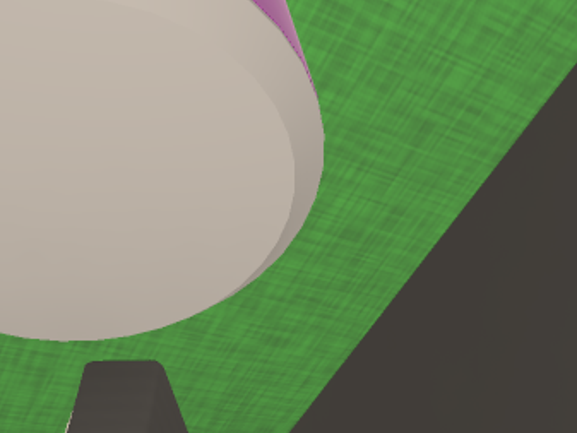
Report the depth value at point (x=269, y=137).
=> Approx. 0.092 m.
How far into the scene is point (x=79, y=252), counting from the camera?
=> Approx. 0.098 m.
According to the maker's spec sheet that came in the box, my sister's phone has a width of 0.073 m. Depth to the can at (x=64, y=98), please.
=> Approx. 0.085 m.
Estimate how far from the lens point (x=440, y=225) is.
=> Approx. 0.296 m.
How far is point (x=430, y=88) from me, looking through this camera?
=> Approx. 0.258 m.
